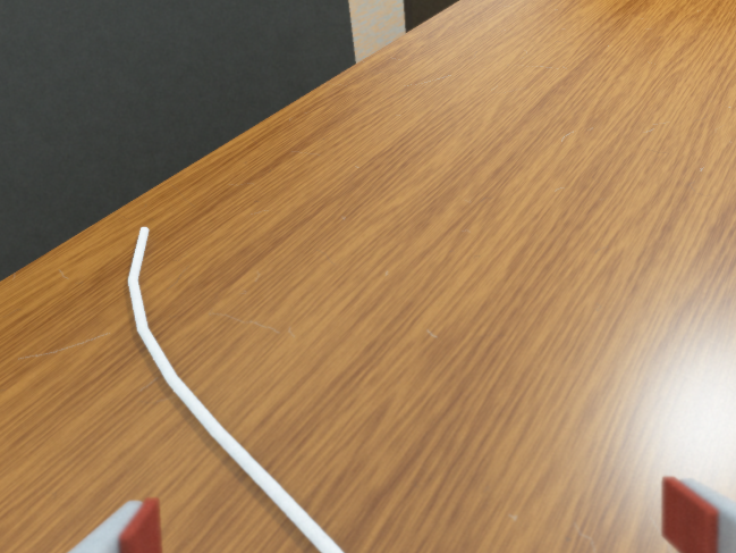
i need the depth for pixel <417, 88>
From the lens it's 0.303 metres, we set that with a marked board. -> 0.303 metres
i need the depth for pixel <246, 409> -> 0.153 metres
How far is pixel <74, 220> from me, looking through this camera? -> 0.504 metres
